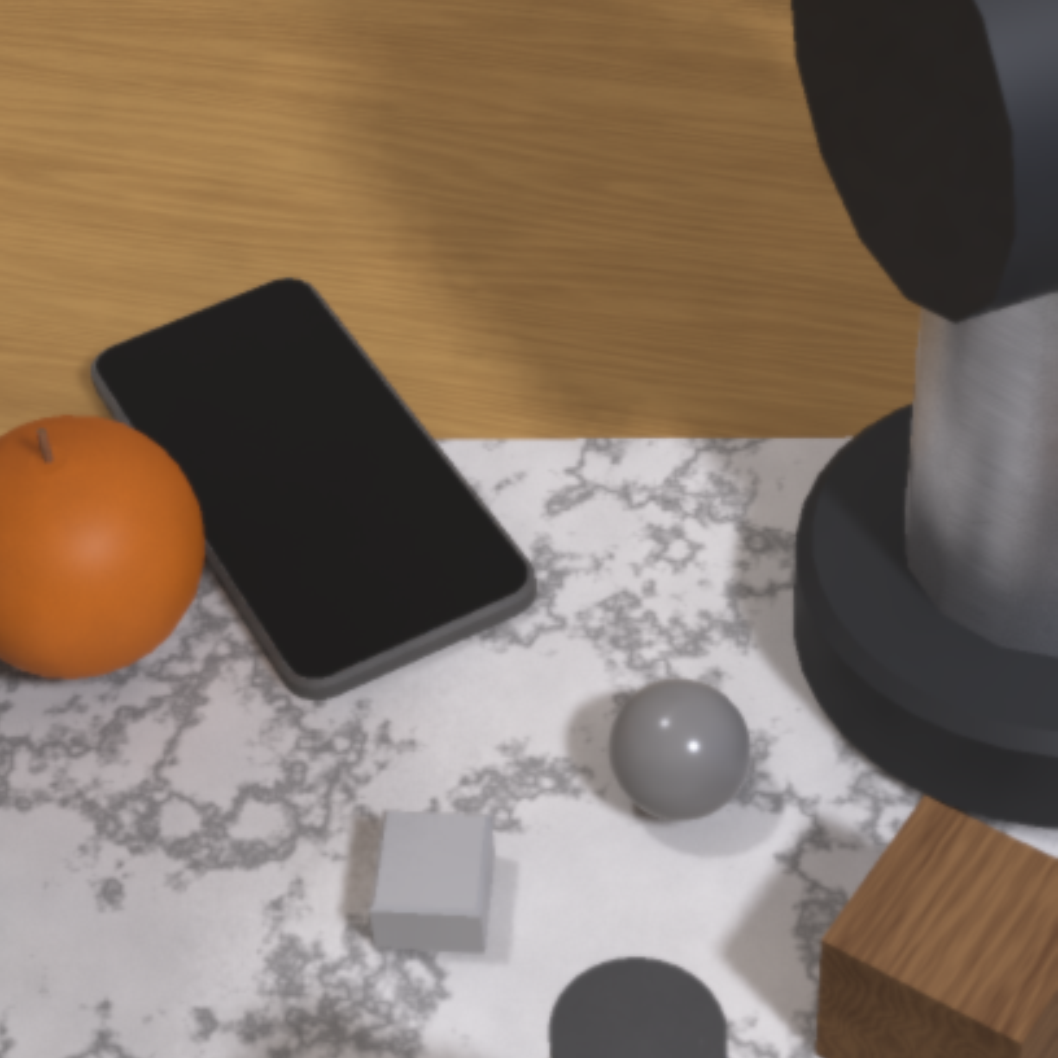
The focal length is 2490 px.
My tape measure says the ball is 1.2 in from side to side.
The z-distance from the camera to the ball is 21.1 in.
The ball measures 1.2 in across.
